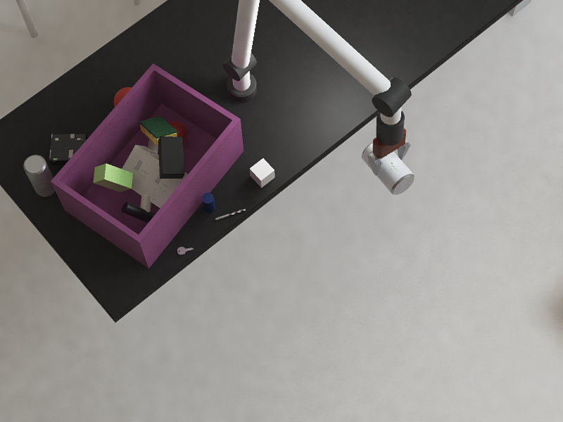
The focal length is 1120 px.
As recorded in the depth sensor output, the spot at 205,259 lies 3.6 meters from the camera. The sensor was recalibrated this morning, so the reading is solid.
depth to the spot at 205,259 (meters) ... 3.6
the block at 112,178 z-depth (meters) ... 2.61
